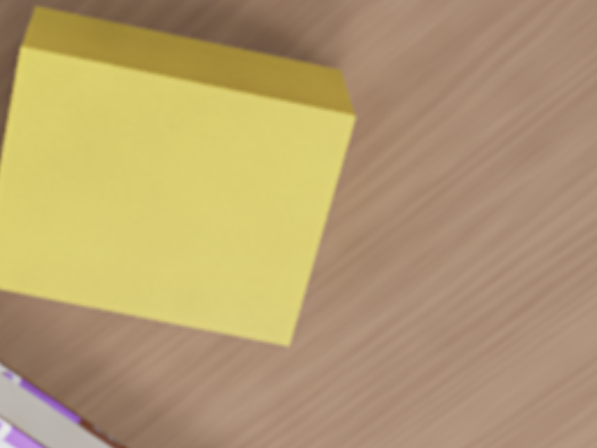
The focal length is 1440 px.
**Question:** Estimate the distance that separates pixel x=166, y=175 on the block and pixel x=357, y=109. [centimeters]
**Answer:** 4.1 centimetres

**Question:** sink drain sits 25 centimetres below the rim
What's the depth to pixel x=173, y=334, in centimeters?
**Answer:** 27.3 centimetres

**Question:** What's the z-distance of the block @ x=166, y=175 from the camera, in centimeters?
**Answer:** 23.5 centimetres

